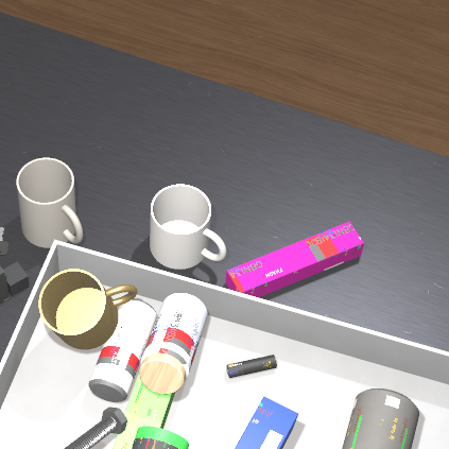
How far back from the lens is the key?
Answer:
Around 6.3 feet
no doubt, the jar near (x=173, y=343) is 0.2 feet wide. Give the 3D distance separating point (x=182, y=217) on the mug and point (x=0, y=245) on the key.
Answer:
Around 0.9 feet
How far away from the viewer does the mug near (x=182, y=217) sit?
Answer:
Around 6.4 feet
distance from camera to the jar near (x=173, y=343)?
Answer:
Around 5.7 feet
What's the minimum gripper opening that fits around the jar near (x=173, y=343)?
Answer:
0.2 feet
